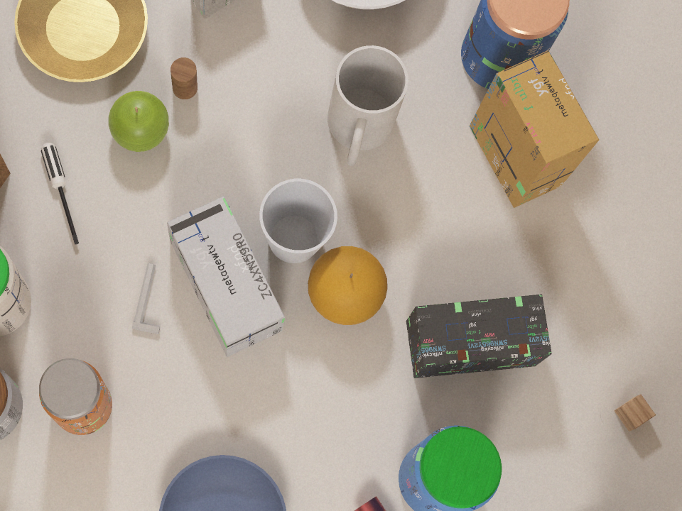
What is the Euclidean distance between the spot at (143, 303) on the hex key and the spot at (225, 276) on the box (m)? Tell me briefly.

Estimated: 0.11 m.

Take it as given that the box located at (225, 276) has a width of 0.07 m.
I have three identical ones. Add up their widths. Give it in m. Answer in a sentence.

That comes to 0.21 m.

